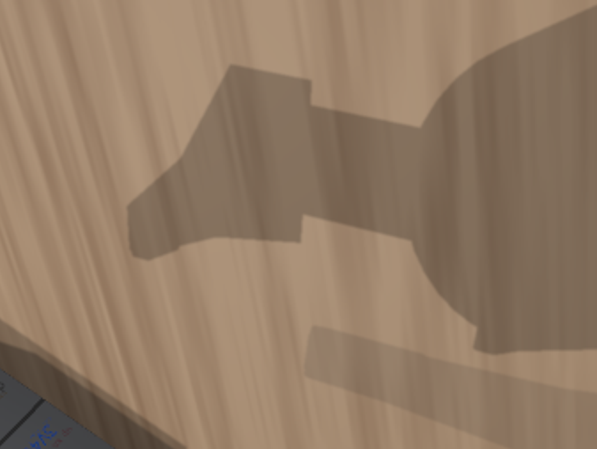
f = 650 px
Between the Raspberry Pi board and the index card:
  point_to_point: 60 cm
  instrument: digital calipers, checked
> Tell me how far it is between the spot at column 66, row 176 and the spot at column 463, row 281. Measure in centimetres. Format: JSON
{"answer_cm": 11.2}
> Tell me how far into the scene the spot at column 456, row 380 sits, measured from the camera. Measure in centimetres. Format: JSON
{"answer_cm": 17.3}
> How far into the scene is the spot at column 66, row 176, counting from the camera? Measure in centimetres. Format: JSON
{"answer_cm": 18.2}
